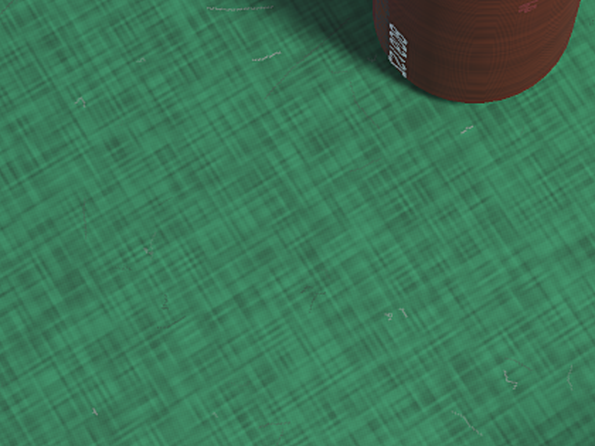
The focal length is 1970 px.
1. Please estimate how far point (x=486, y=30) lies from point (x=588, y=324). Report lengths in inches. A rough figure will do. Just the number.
4
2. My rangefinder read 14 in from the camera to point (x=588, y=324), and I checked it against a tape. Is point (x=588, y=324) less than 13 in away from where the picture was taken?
Nope.
